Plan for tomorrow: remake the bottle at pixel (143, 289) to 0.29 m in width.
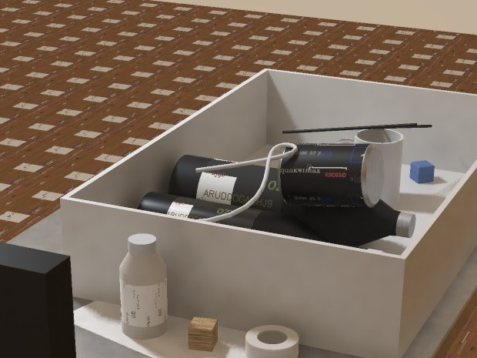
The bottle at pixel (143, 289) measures 0.05 m across.
